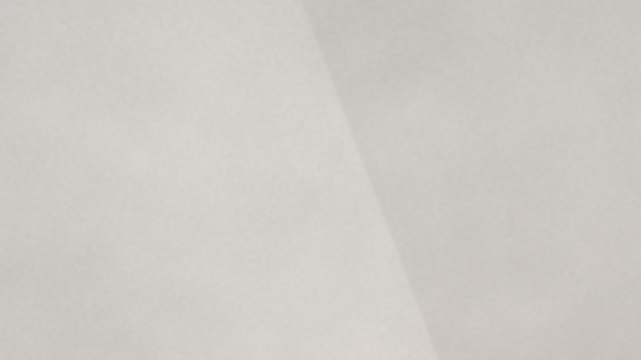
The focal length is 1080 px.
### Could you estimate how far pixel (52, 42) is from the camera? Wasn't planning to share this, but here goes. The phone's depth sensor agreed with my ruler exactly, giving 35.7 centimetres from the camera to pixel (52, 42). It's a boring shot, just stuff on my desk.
35.7 centimetres.

